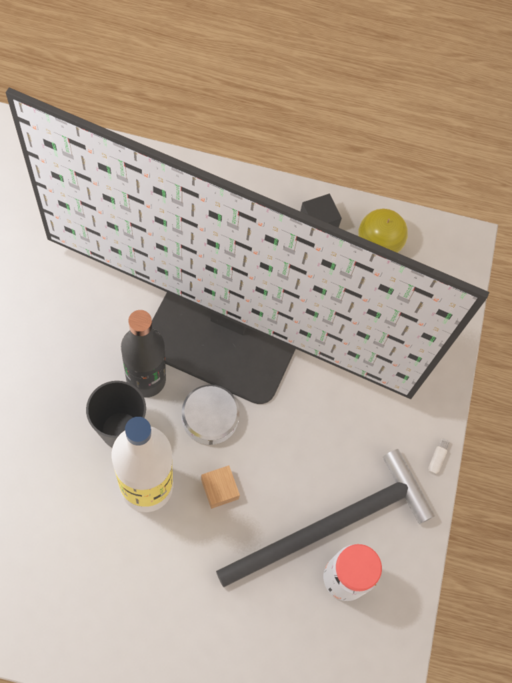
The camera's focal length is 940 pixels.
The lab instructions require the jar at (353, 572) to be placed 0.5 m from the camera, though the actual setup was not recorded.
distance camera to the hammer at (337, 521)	1.34 m
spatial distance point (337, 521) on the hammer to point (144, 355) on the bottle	0.36 m
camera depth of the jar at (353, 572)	1.22 m
